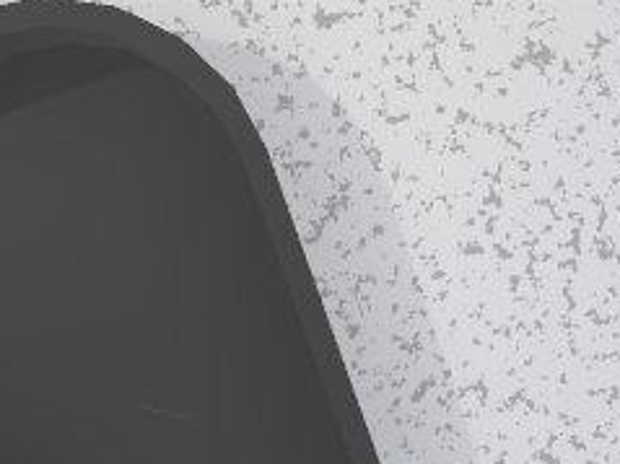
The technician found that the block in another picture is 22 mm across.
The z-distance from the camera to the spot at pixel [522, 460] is 245 mm.
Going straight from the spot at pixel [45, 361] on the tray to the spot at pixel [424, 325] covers 108 mm.
